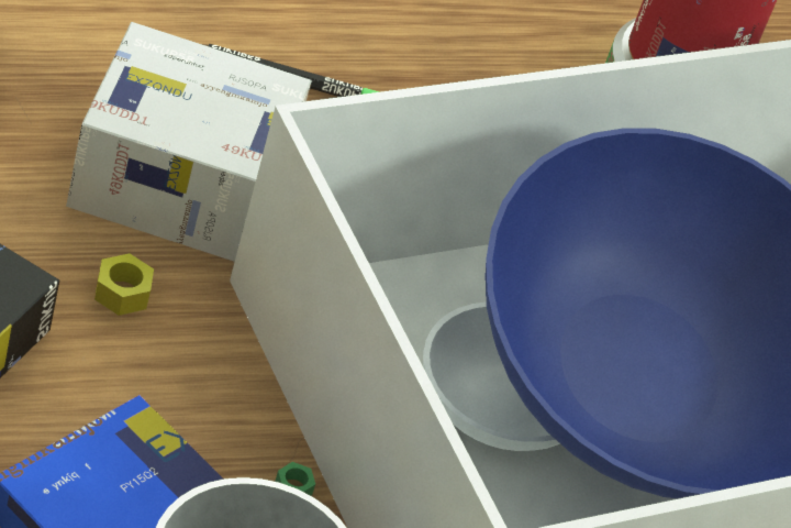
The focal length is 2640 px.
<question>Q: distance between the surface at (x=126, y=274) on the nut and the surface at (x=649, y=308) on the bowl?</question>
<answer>0.26 m</answer>
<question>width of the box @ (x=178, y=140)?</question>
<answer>0.09 m</answer>
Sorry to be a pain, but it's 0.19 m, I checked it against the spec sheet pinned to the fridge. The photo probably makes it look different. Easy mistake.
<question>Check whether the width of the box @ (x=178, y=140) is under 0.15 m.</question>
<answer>no</answer>
